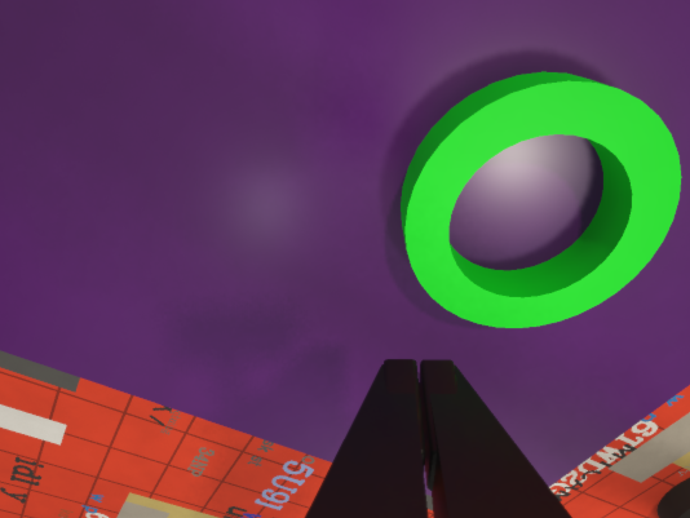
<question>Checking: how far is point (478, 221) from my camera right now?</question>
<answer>20.5 centimeters.</answer>
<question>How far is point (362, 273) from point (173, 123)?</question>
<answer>11.1 centimeters.</answer>
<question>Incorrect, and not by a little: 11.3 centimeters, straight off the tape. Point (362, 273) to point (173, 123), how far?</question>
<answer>11.3 centimeters.</answer>
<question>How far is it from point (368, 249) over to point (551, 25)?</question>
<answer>12.3 centimeters.</answer>
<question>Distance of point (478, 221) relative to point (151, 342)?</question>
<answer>19.8 centimeters.</answer>
